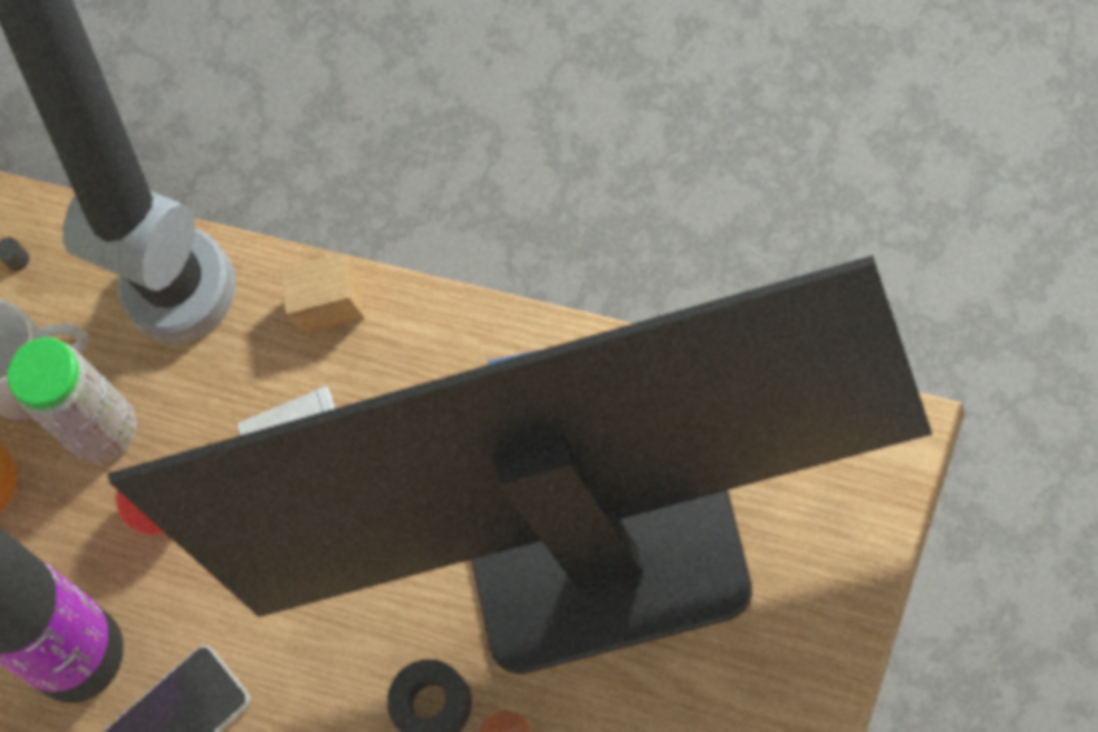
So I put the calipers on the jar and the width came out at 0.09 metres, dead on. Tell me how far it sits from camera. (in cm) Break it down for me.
True span = 9.0 cm (given)
Opposite edges: (45, 426), (97, 373)
Apparent span = √((97 - 45)² + (426 - 373)²) = 74 px
Focal length ≈ 2970 px
Distance from the camera = focal length × true span / apparent span = 2970 × 9.0 / 74 = 361.2 cm
